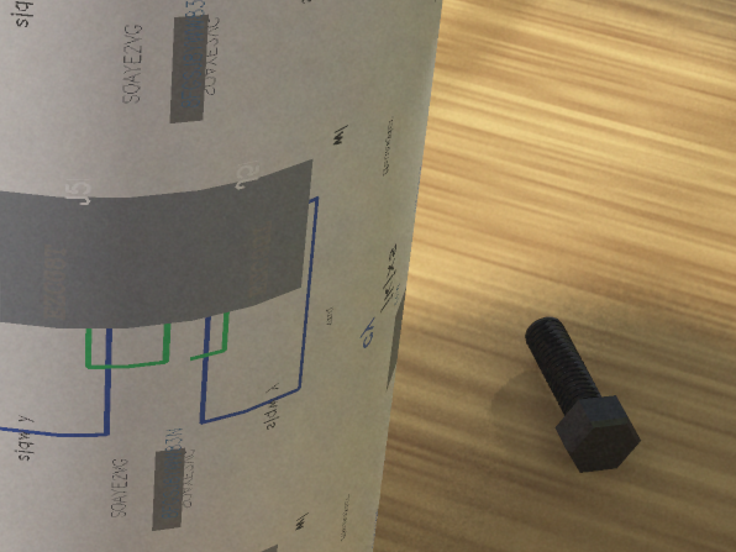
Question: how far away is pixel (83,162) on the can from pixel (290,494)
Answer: 5.4 cm

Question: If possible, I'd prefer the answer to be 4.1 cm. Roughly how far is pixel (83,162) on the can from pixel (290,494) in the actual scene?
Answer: 5.4 cm

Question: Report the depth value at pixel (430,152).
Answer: 35.5 cm

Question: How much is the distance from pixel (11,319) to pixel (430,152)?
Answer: 15.7 cm

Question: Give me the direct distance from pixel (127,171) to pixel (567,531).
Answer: 11.3 cm

